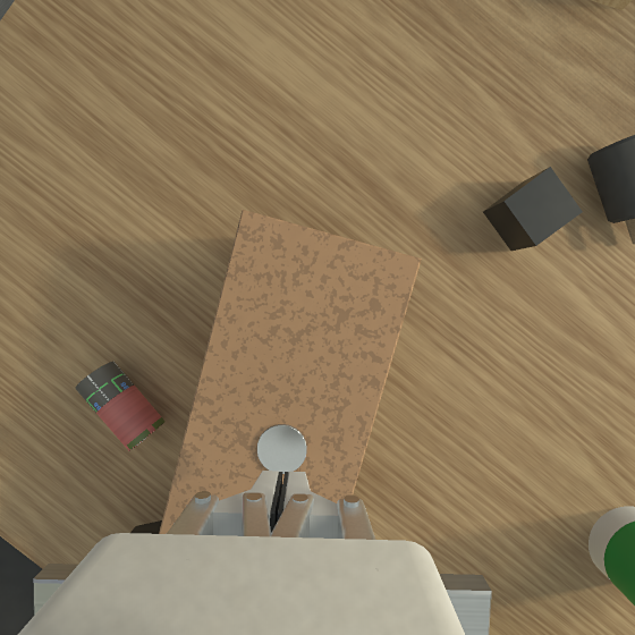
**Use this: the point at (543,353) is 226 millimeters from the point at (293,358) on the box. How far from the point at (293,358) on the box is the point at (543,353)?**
Based on your figure, 226 millimeters.

